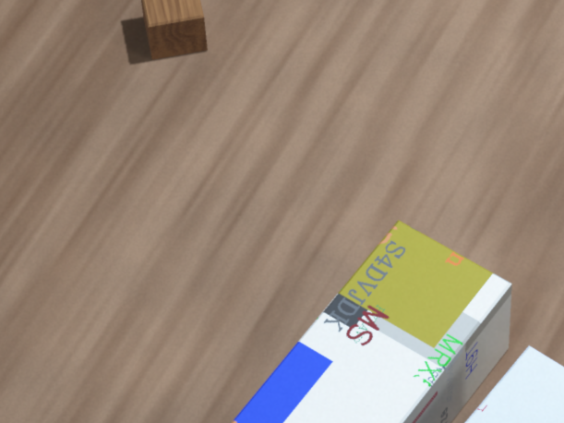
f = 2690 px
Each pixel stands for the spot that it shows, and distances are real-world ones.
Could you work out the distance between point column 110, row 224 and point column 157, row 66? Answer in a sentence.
From point column 110, row 224 to point column 157, row 66 it is 7 cm.
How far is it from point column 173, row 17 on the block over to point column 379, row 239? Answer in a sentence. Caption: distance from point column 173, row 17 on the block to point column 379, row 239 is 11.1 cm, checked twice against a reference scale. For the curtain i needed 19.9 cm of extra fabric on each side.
As the crow flies, point column 173, row 17 on the block to point column 379, row 239 is 11.1 cm.
